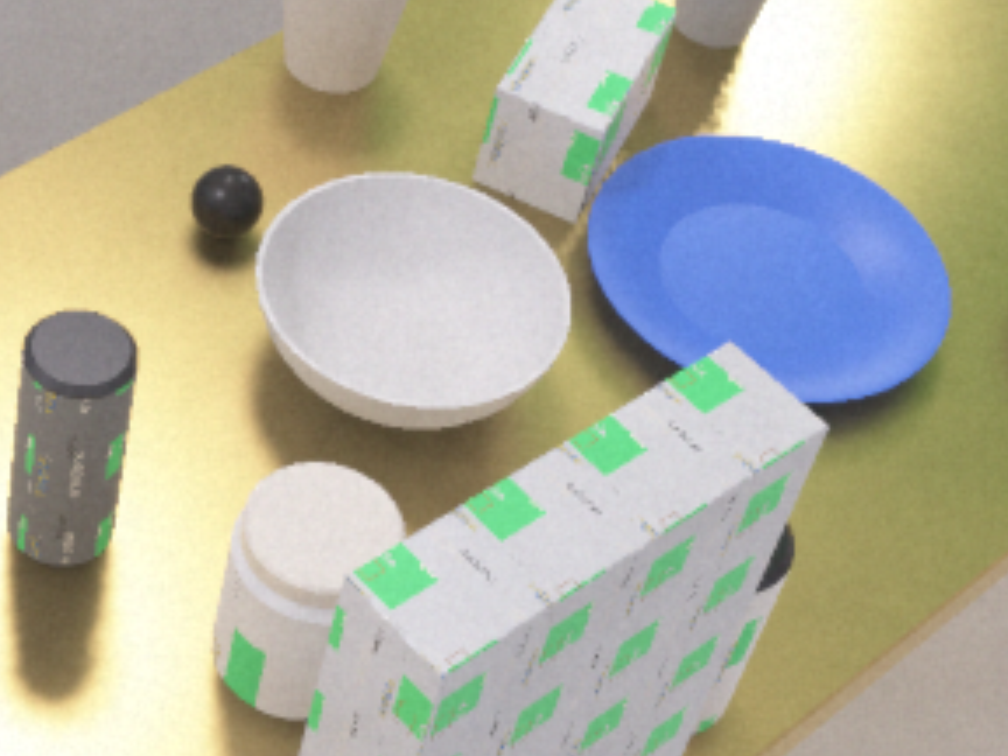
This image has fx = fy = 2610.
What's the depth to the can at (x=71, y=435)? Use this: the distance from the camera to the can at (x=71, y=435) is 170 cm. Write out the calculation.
Depth = 170.0 cm (as stated)
Answer: 170.0 cm
